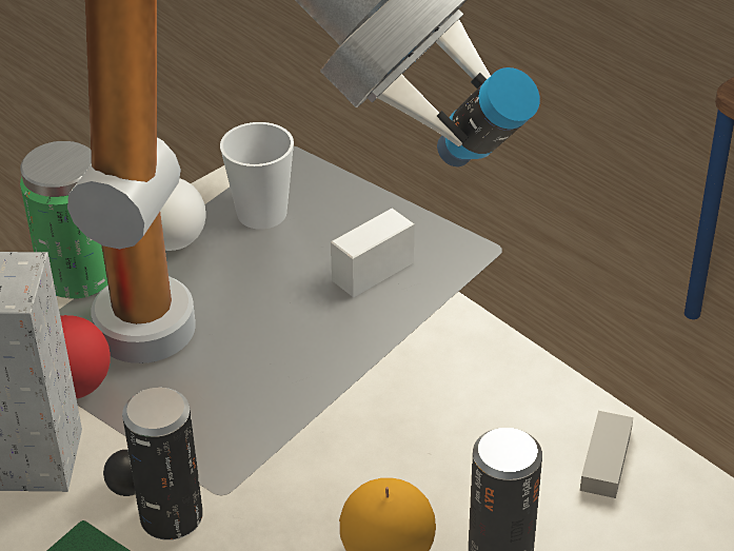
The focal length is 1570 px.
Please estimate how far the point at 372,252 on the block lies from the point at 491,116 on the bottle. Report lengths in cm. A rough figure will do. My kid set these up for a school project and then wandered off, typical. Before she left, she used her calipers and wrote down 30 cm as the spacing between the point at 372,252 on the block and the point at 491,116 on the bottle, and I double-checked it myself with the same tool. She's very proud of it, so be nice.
30 cm
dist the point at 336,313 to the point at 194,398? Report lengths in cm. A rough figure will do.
14 cm
